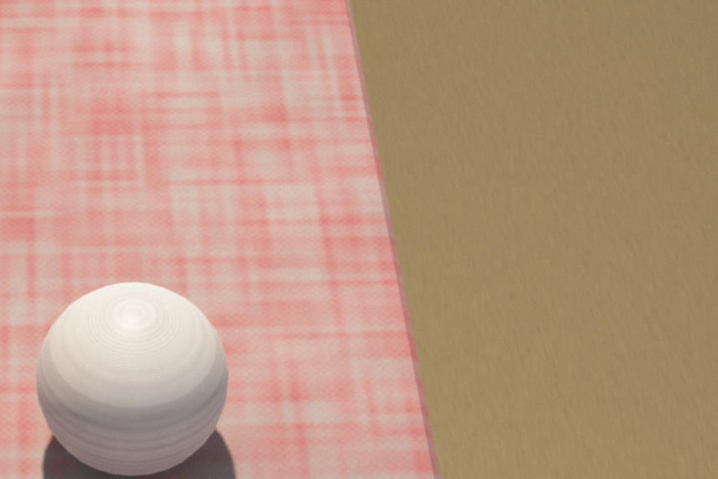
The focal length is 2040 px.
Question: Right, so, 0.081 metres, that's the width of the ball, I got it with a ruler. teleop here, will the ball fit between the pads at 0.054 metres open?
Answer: Nope.

